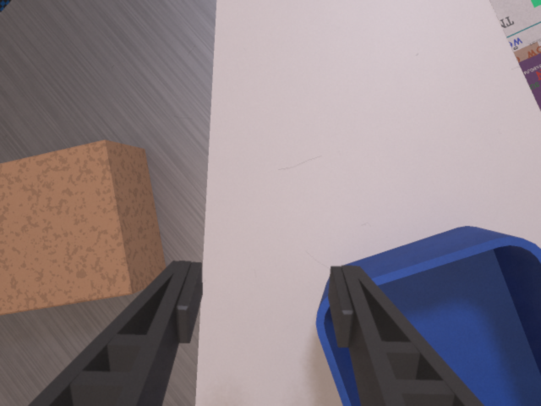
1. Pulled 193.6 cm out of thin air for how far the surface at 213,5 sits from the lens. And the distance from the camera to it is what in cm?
I'd say 24.7 cm.
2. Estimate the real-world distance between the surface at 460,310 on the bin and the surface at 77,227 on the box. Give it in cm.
Approximately 18.8 cm.
